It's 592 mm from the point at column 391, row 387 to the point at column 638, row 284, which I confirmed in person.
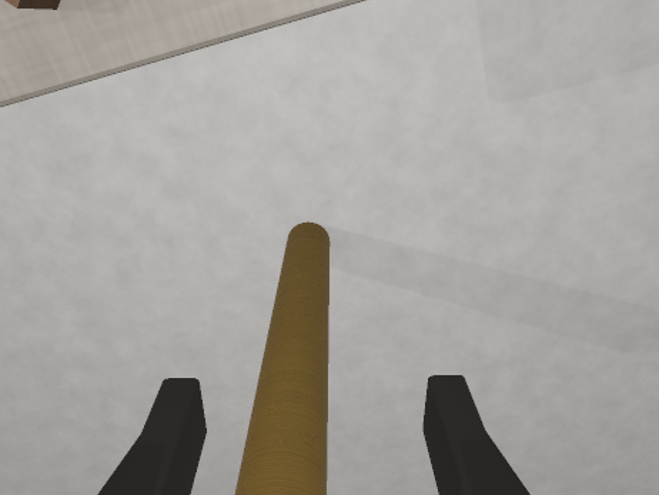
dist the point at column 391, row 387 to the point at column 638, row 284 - 592 mm
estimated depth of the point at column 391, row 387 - 1167 mm
